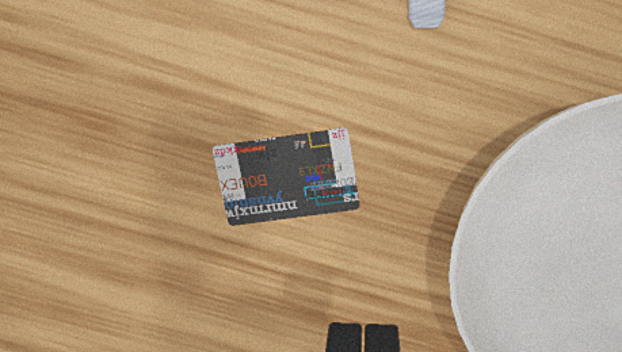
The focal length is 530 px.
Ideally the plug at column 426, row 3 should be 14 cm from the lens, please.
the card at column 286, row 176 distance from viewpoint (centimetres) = 34
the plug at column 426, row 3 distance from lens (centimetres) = 29.1
